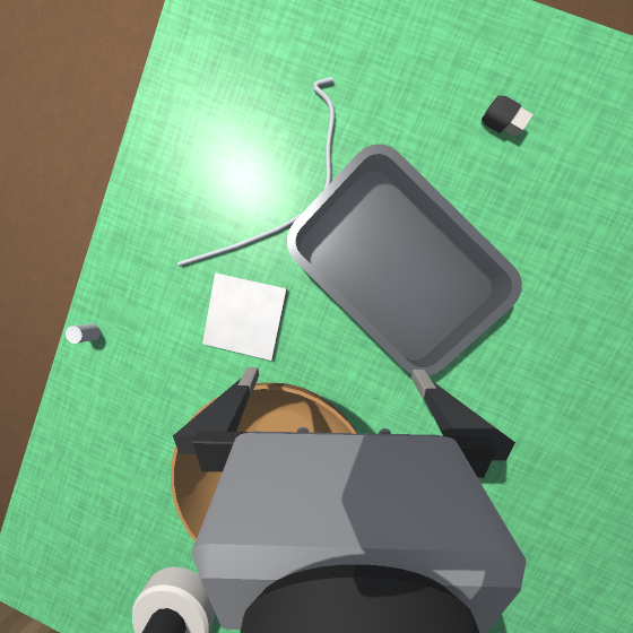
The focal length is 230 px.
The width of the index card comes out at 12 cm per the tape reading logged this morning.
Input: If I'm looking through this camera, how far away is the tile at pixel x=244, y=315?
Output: 23.5 cm
